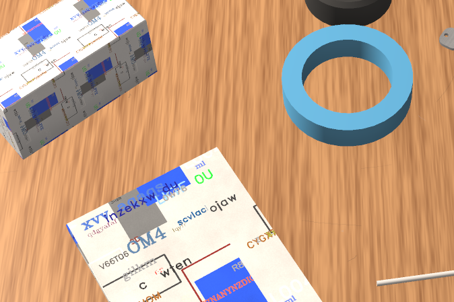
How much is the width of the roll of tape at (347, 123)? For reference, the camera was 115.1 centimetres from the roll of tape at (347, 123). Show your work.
Depth ~ 115.1 cm (given)
Edge pixels: (282, 85), (412, 85)
Apparent span = 412 - 282 = 130 px
Focal length ~ 1190 px
True span = depth * apparent span / focal length = 115.1 * 130 / 1190 = 12.6 cm
